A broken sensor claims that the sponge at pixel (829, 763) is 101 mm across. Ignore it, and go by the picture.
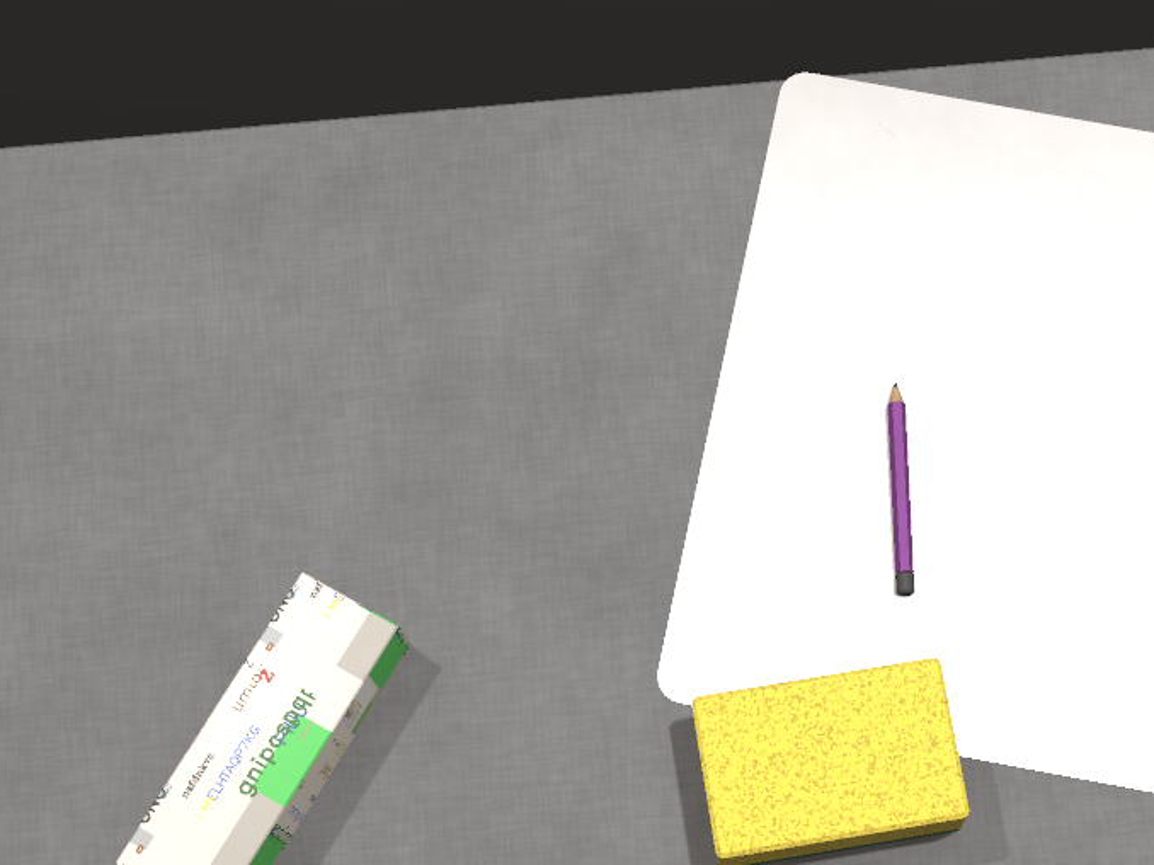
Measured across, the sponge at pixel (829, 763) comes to 74 mm.
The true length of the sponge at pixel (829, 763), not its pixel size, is 108 mm.
